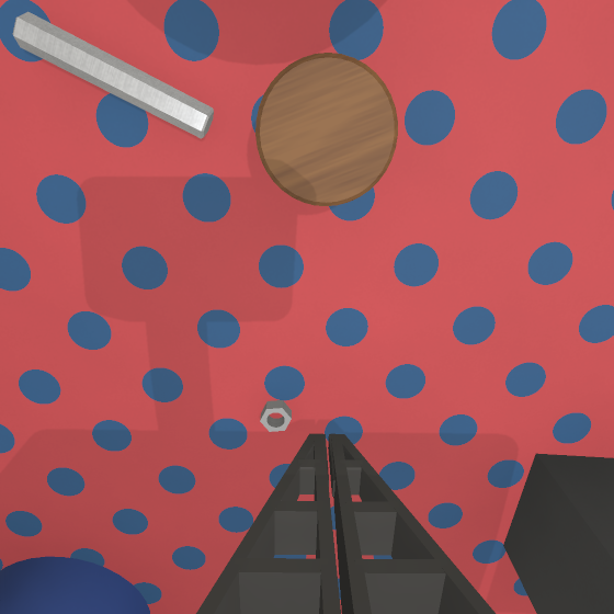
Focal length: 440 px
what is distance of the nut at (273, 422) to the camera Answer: Approx. 157 mm.
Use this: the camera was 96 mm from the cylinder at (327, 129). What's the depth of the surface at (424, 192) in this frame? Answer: Approx. 127 mm.
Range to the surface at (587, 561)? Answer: Approx. 133 mm.
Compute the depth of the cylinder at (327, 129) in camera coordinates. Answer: 96 mm.
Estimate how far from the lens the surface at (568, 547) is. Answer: Approx. 142 mm.
